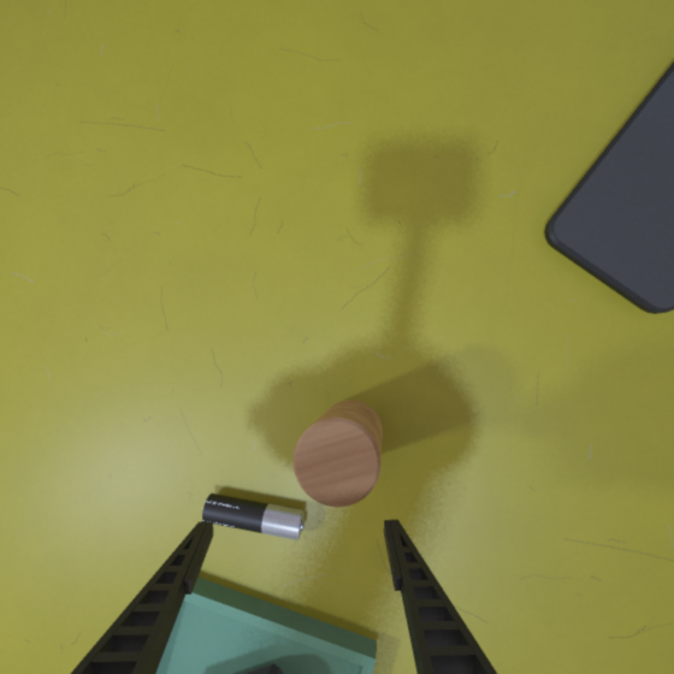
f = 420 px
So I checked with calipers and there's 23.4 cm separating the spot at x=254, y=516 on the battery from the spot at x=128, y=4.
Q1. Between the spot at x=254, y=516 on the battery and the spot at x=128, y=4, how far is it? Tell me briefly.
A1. It's 23.4 cm, as stated.

